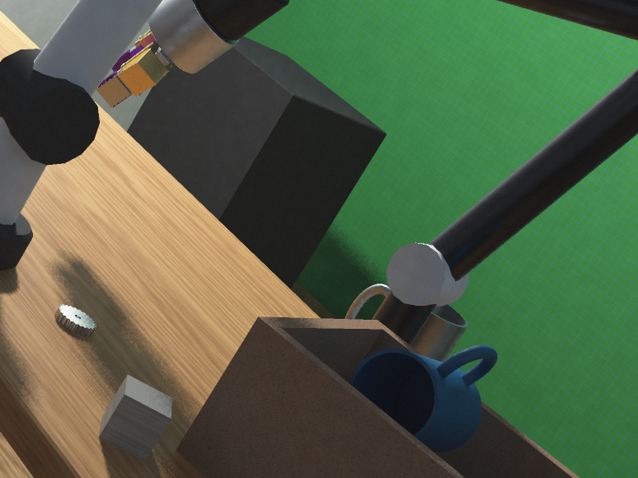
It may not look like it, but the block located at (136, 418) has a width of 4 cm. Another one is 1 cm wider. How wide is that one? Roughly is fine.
5 cm

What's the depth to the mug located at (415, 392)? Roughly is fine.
113 cm

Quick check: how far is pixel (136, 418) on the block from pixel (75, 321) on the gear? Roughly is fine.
17 cm

